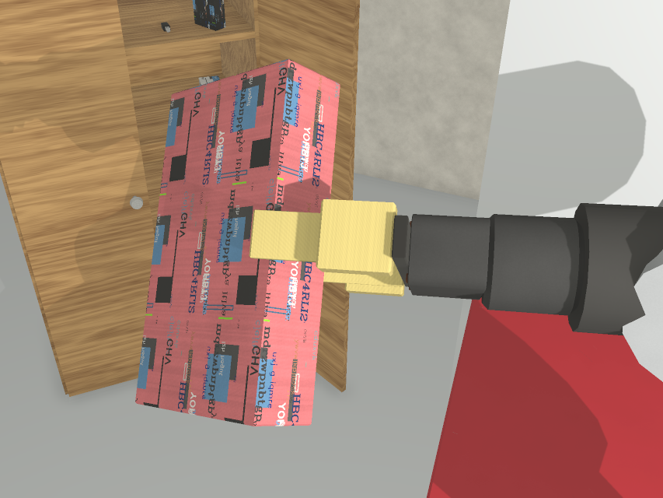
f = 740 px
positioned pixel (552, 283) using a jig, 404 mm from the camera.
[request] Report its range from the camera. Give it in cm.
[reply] 40.4
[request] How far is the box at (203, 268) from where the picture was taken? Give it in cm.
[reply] 44.1
